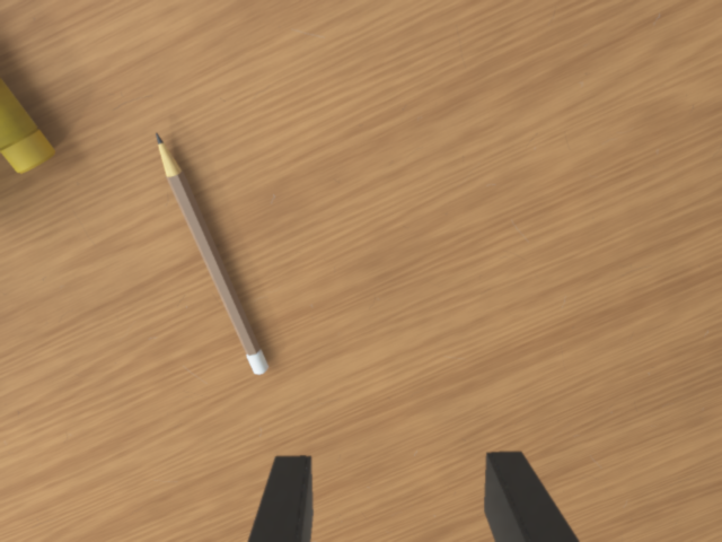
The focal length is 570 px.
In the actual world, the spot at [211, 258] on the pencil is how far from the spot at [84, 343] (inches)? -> Approx. 3.1 in.
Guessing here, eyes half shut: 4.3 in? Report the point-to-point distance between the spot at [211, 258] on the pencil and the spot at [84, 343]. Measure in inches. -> Approx. 3.1 in.
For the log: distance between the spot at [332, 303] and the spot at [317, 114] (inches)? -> Approx. 3.5 in.
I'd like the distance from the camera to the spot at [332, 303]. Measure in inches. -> Approx. 10.9 in.
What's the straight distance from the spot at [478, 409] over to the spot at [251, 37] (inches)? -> Approx. 8.7 in.
